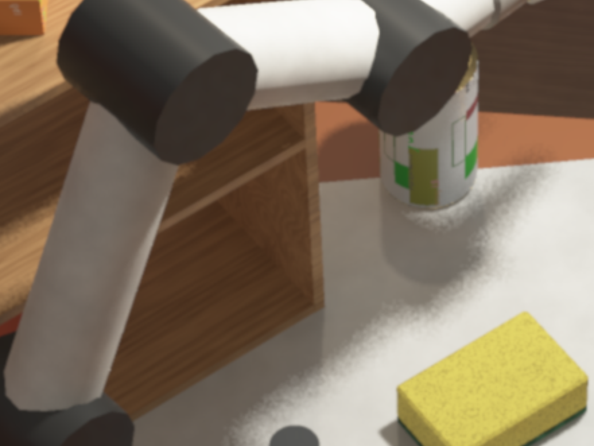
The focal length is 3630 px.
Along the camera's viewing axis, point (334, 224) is 2.43 m out.
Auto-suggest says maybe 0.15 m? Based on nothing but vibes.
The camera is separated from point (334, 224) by 2.43 m.
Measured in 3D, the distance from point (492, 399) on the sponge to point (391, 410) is 0.08 m.
